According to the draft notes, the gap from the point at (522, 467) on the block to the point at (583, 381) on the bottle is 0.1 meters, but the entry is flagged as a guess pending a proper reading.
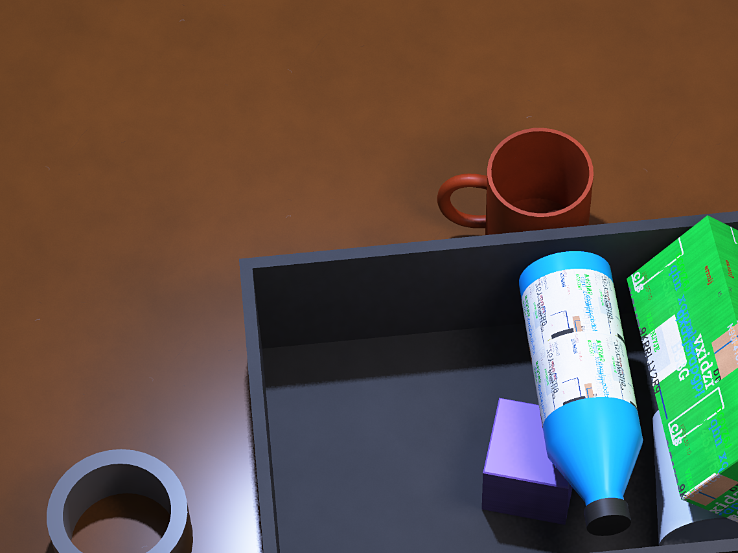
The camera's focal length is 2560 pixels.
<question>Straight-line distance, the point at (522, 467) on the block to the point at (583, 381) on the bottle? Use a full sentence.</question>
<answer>Going straight from the point at (522, 467) on the block to the point at (583, 381) on the bottle covers 0.08 meters.</answer>
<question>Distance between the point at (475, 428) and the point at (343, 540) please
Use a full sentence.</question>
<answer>As the crow flies, the point at (475, 428) to the point at (343, 540) is 0.13 meters.</answer>
